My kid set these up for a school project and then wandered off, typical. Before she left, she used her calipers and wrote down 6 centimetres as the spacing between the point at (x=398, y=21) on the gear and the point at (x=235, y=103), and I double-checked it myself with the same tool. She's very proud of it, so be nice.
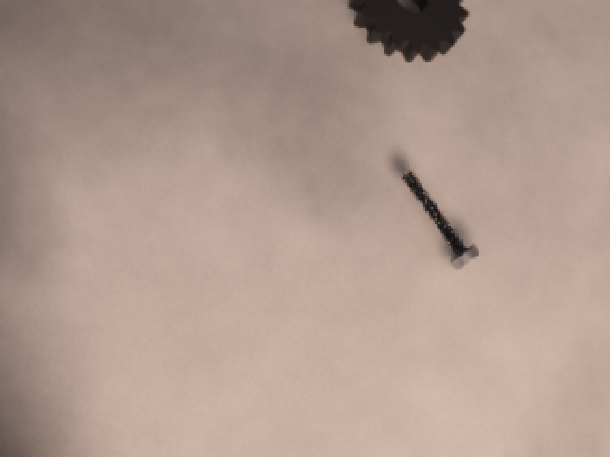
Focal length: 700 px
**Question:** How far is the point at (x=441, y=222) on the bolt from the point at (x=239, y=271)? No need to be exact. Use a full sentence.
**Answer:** The 3D distance between the point at (x=441, y=222) on the bolt and the point at (x=239, y=271) comes to 6 centimetres.

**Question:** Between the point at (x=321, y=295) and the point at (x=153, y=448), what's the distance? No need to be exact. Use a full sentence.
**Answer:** In the real scene, the point at (x=321, y=295) and the point at (x=153, y=448) are separated by 6 centimetres, point to point.

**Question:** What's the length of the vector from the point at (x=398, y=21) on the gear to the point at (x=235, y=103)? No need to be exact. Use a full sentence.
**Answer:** The vector from the point at (x=398, y=21) on the gear to the point at (x=235, y=103) has a length of 6 centimetres.

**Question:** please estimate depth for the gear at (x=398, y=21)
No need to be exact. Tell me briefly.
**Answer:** The depth at the gear at (x=398, y=21) is 22 centimetres.

